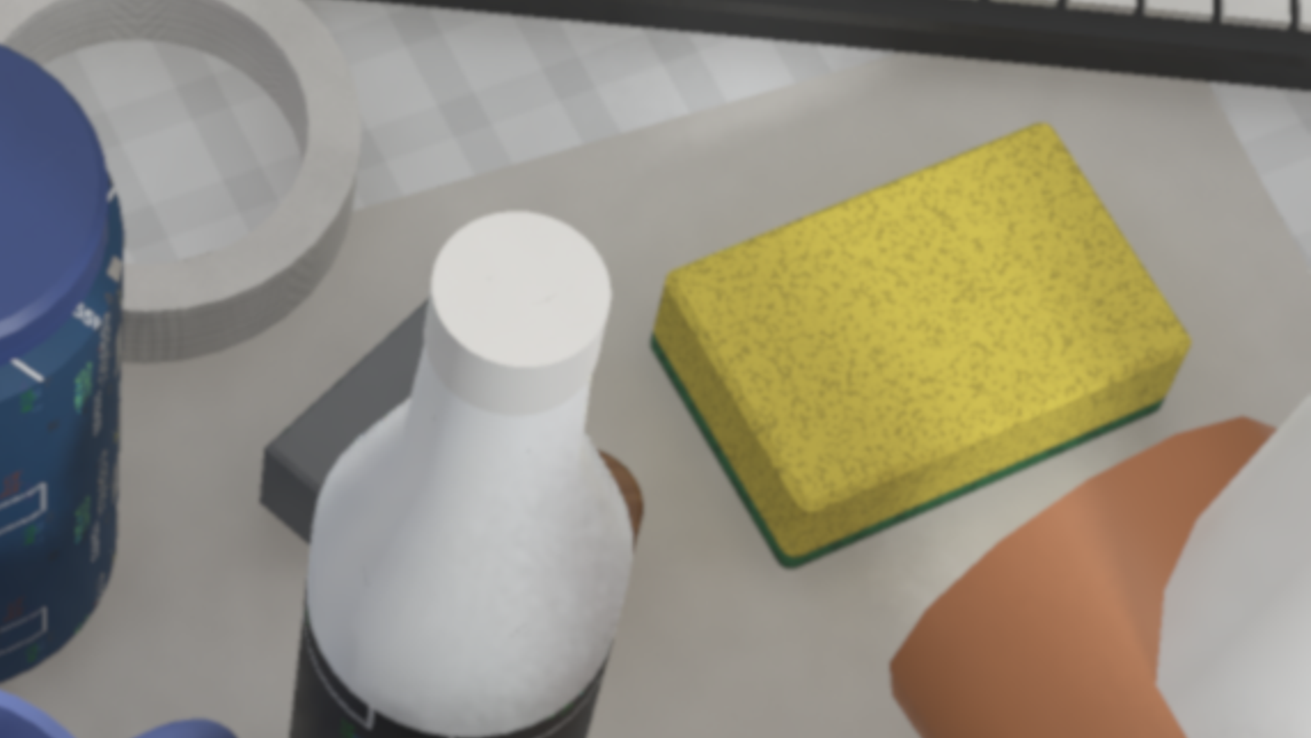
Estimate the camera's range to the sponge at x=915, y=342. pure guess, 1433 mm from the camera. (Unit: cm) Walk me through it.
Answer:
Physical size ≈ 10.7 cm
Opposite edges: (703, 433), (1131, 247)
Size in the image = √((1131 - 703)² + (433 - 247)²) = 467 px
Focal length ≈ 4130 px
Distance = focal length × physical size / size in the image = 4130 × 10.7 / 467 = 94.6 cm
